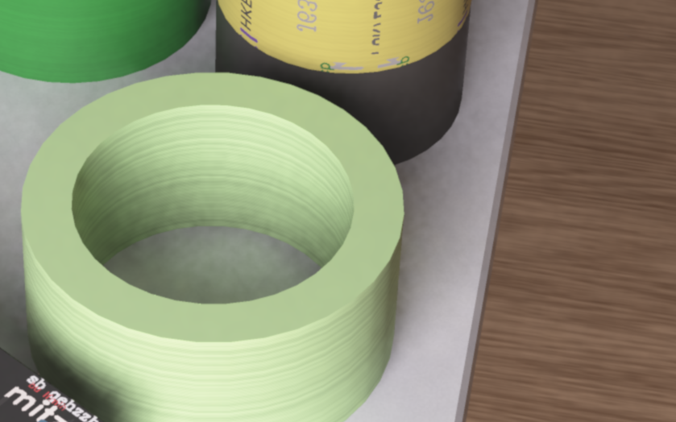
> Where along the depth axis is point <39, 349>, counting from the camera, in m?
0.759
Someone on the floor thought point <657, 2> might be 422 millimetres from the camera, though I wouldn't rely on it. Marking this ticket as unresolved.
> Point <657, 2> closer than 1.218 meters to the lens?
nope
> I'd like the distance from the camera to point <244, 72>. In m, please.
0.819
